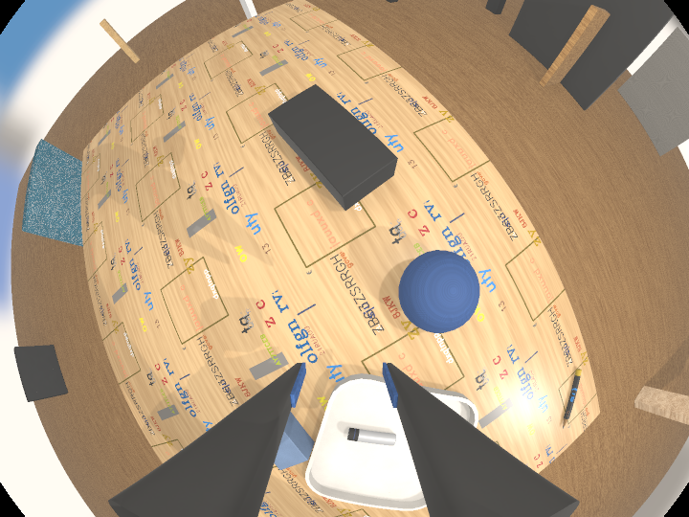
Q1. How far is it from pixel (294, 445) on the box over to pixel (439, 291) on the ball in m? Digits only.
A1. 0.199

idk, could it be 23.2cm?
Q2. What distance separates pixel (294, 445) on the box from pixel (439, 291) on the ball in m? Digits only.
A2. 0.199

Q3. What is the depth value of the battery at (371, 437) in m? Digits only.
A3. 0.217

